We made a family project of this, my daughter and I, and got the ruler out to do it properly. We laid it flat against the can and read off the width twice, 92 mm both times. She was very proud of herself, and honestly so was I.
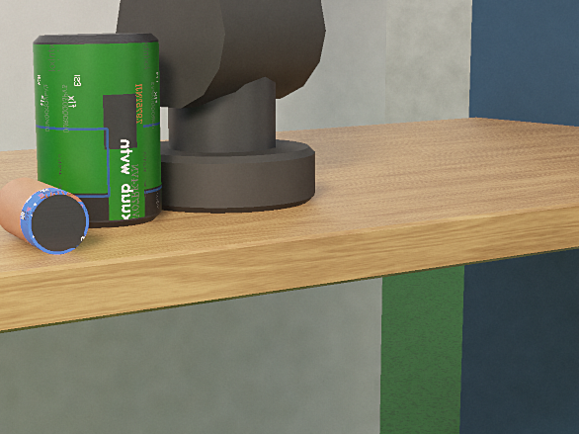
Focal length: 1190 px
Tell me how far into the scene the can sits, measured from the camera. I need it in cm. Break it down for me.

Actual size = 9.2 cm (given)
Edges: (35, 132), (159, 129)
Size in pixels = sqrt((159 - 35)**2 + (132 - 129)**2) = 124 px
Depth = focal length * actual size / size in pixels = 1190 * 9.2 / 124 = 88.3 cm
